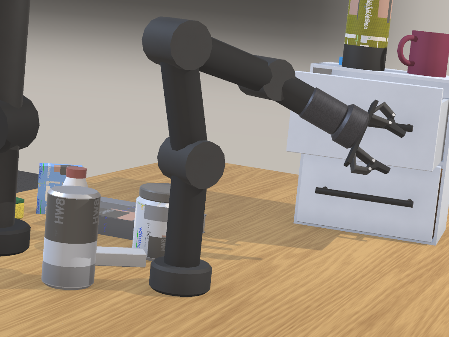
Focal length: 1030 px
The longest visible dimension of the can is 0.4 feet.
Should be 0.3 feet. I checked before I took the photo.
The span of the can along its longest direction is 0.3 feet.
